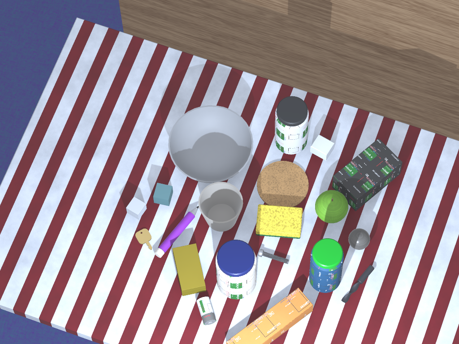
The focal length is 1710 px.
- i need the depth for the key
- I'd say 3.42 m.
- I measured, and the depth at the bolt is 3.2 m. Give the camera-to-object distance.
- Using the given value, 3.2 m.
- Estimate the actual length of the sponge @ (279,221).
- 0.08 m end to end.
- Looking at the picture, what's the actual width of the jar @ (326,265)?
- 0.06 m
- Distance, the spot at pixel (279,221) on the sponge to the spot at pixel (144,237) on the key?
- 0.26 m
